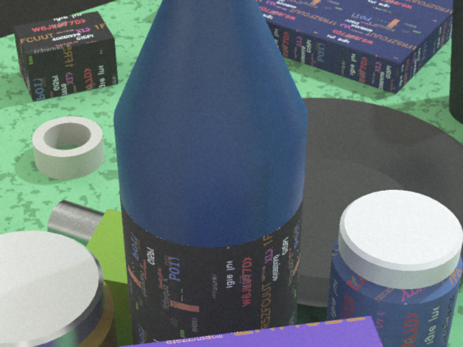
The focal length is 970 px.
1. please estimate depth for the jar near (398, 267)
roughly 420mm
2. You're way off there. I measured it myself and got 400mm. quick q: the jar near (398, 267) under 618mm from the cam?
yes
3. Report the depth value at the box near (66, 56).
roughly 678mm
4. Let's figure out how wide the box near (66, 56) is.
roughly 72mm
